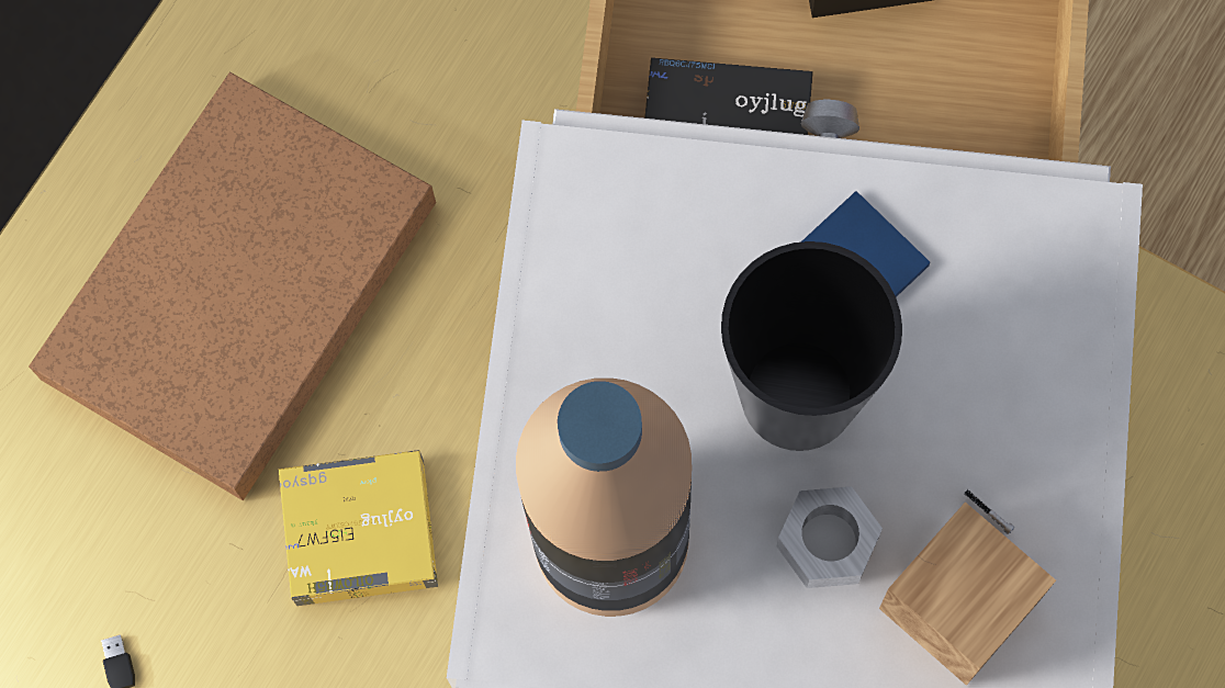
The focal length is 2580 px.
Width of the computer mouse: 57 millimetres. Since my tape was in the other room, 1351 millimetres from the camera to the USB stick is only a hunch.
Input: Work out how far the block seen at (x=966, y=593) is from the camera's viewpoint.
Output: 1059 millimetres.
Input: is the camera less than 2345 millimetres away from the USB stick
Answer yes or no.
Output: Yes.
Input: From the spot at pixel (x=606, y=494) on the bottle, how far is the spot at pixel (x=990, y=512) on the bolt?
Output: 241 millimetres.
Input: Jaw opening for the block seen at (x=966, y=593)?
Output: 49 millimetres.
